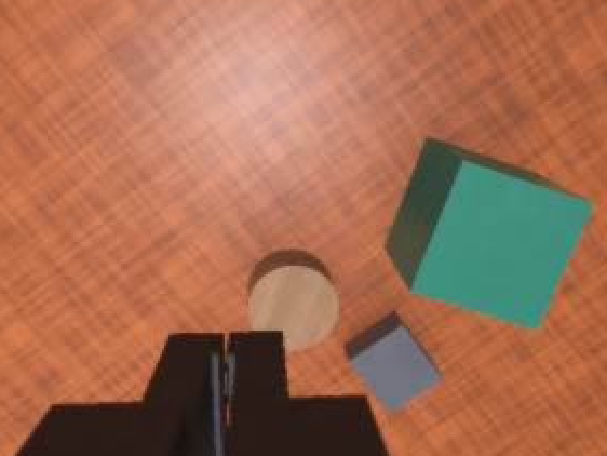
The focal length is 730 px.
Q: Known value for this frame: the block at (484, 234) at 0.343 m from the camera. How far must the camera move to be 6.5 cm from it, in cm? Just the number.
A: 27.8
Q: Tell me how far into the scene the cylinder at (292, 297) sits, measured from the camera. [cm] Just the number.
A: 38.6
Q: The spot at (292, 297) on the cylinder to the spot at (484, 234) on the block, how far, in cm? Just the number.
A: 10.5
